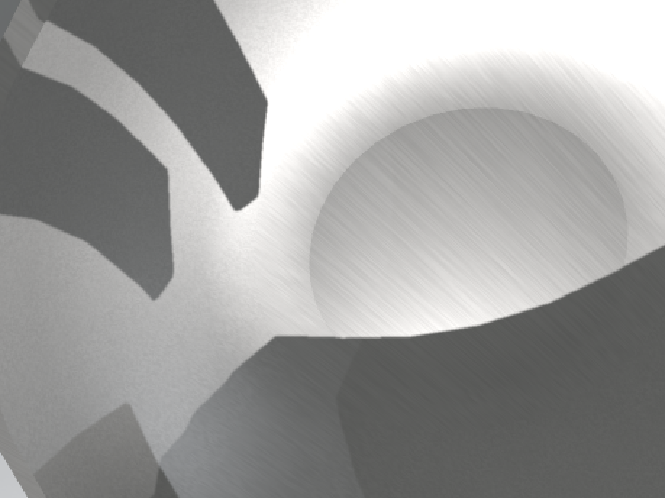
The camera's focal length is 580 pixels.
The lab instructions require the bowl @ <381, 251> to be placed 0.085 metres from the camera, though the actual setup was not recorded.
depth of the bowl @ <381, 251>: 0.118 metres.
